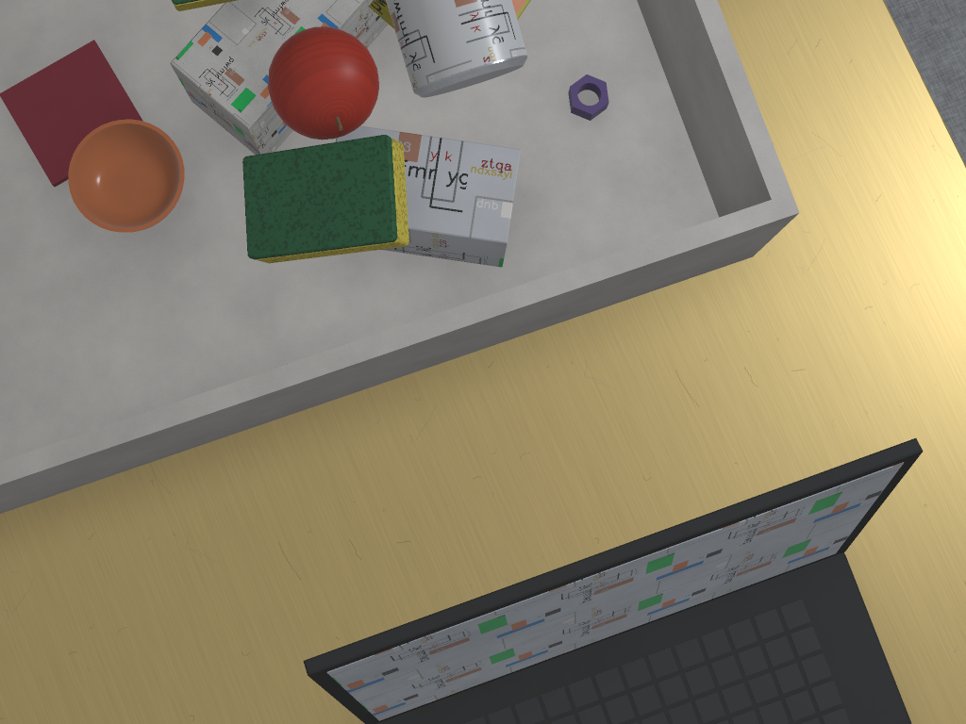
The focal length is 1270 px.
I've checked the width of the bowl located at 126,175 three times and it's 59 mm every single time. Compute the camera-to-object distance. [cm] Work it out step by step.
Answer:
Actual size ≈ 5.9 cm (your figure)
Opposite edges: (68, 176), (184, 176)
Size in pixels = 184 - 68 = 116 px
Depth = focal length * actual size / size in pixels = 1270 * 5.9 / 116 = 64.6 cm
